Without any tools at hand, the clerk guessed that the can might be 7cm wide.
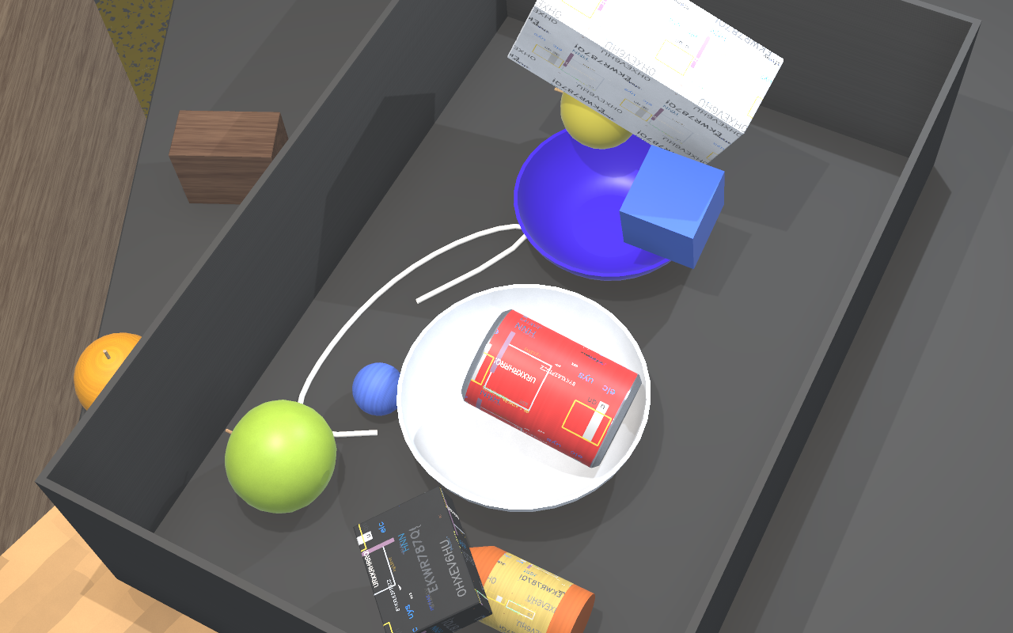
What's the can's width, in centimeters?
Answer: Approximately 7.2cm.
